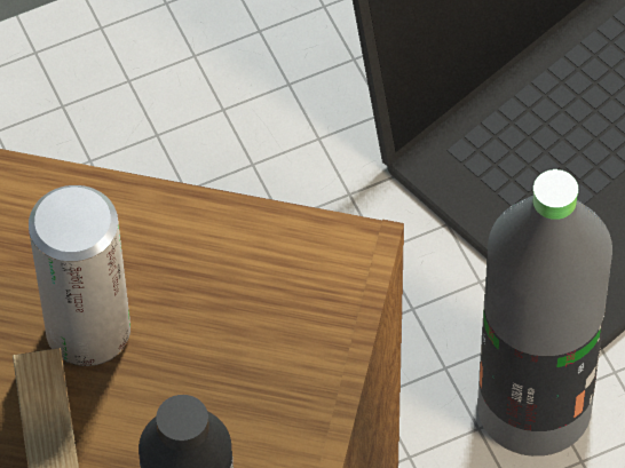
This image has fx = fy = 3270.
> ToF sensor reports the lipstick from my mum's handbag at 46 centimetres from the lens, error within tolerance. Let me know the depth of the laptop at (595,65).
266 centimetres.
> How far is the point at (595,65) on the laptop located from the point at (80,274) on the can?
83 centimetres.
